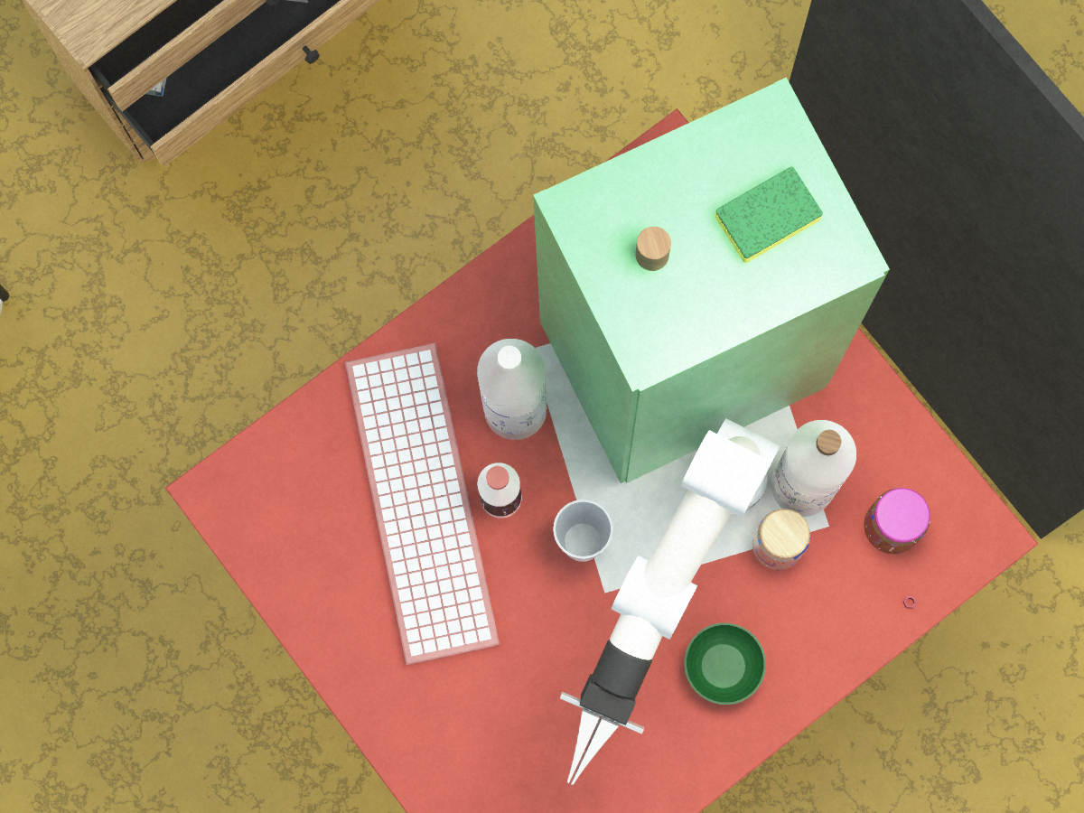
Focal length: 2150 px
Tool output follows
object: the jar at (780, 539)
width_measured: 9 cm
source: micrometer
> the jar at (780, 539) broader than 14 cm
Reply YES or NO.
NO
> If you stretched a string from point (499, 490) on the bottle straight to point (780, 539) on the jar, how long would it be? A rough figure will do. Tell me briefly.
Straight line: 49 cm.
